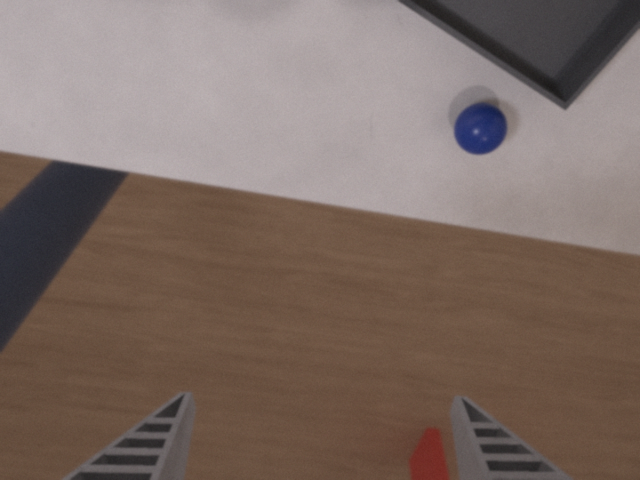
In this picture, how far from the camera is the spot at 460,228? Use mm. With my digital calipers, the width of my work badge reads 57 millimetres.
Roughly 1419 millimetres from the viewpoint.

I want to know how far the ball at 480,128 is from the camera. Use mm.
Its depth is about 251 millimetres.

